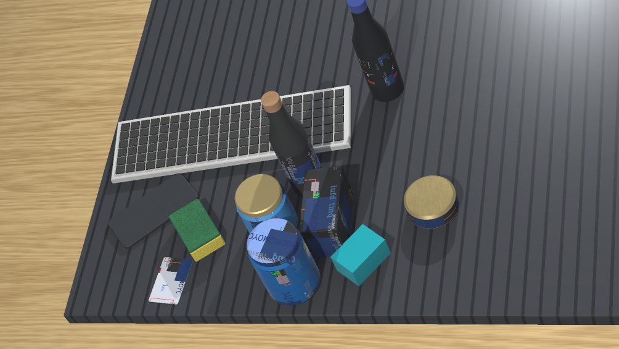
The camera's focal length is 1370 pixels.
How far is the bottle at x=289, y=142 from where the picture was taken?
Somewhere near 2.19 meters.

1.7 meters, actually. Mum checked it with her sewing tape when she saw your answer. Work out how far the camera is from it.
The depth is 1.7 meters.

